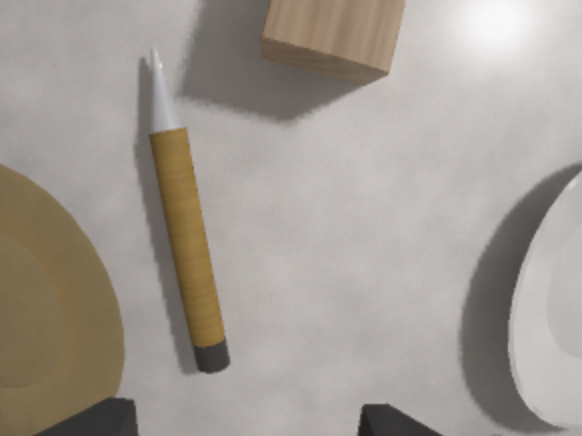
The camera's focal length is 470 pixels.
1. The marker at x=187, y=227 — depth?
around 7.5 in
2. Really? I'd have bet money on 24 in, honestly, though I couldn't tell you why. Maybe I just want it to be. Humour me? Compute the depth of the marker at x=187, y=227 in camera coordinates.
around 7.5 in
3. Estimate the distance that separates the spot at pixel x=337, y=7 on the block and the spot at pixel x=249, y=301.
around 5.2 in
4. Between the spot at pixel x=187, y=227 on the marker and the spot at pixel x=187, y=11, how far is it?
around 3.8 in
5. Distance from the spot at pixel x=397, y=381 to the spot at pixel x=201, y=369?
around 3.9 in
